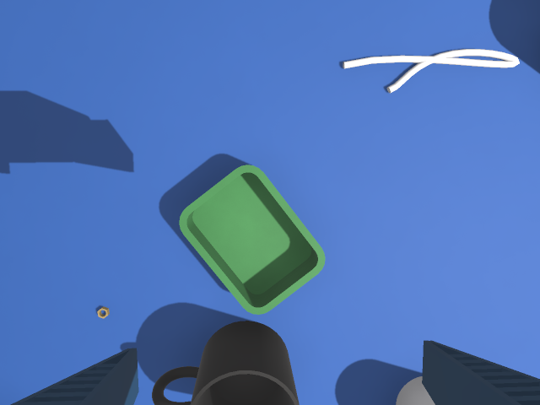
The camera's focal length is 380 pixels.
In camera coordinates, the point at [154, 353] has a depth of 393mm.
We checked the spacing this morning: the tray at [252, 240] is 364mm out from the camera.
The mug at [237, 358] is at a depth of 303mm.
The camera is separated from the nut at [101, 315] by 363mm.
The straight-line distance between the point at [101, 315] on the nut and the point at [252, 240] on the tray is 161mm.
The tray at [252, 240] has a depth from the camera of 364mm.
